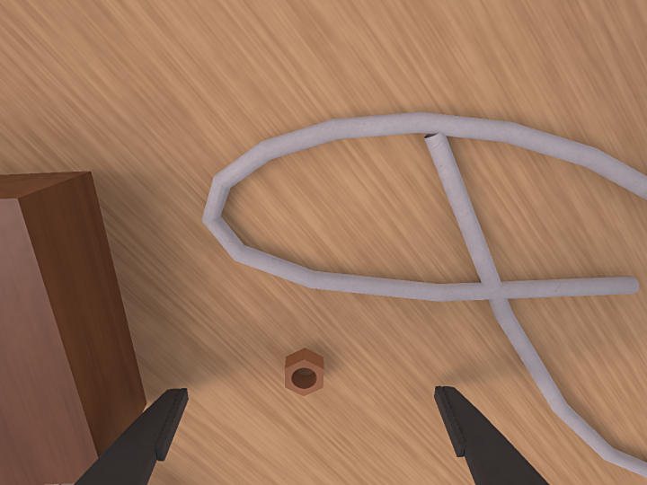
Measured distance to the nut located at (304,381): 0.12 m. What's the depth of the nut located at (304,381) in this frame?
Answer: 0.12 m
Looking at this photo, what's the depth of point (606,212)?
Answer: 0.11 m
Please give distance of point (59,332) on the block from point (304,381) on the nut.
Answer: 0.06 m
